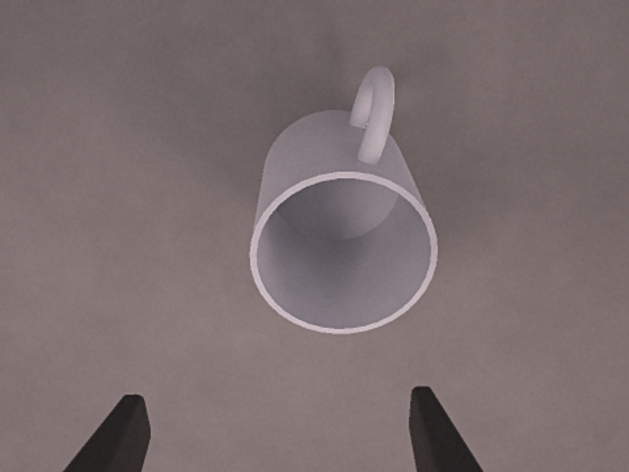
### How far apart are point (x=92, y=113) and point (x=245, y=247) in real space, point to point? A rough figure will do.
About 12 cm

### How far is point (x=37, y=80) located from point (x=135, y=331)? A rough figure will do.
About 17 cm

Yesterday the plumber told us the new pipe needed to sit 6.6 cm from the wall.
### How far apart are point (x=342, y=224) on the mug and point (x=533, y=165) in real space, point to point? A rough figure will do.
About 12 cm

